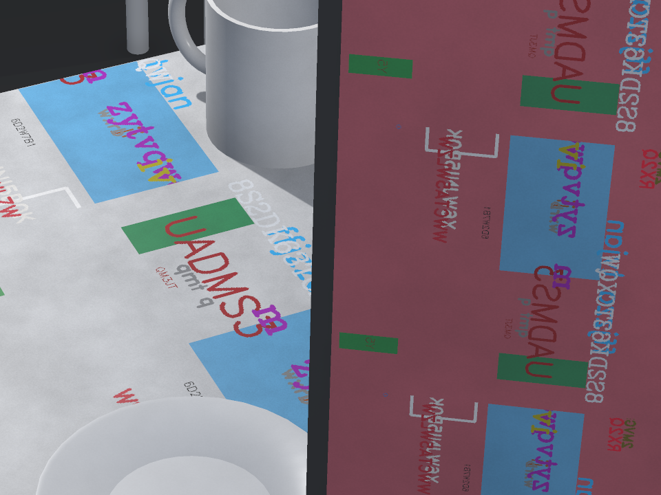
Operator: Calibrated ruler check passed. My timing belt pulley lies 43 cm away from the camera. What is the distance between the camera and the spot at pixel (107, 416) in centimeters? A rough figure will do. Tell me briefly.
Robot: About 127 cm.
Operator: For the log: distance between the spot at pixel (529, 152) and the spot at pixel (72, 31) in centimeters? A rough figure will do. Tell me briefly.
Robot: About 237 cm apart.
